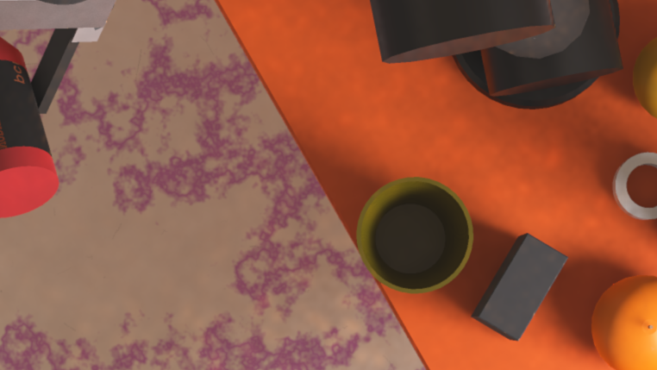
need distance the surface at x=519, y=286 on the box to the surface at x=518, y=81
0.15 m.
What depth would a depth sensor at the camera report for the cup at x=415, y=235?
1.96 m.
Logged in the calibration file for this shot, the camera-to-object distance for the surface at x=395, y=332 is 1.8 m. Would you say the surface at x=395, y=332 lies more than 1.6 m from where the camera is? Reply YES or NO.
YES.
